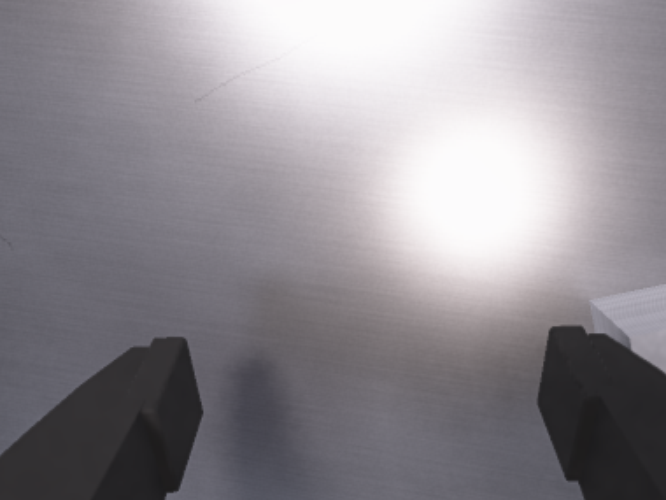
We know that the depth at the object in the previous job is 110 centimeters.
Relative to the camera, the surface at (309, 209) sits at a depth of 14 centimeters.
